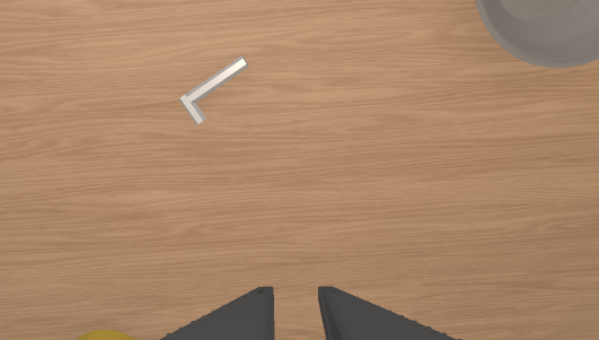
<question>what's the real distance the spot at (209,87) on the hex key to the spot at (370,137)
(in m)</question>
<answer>0.138 metres</answer>
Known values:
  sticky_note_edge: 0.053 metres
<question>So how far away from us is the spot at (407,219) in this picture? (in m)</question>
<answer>0.351 metres</answer>
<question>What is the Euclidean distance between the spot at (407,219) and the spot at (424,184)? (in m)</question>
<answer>0.035 metres</answer>
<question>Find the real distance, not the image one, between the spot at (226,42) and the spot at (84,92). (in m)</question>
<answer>0.122 metres</answer>
